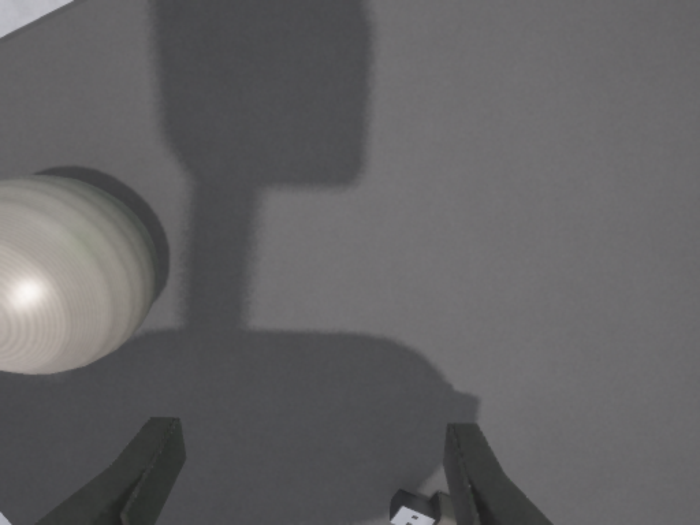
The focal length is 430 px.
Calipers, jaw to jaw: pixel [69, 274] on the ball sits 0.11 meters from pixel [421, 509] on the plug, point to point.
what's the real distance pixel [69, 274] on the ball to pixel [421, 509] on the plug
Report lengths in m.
0.11 meters

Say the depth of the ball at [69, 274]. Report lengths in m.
0.074 meters

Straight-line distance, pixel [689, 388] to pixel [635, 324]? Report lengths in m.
0.026 meters

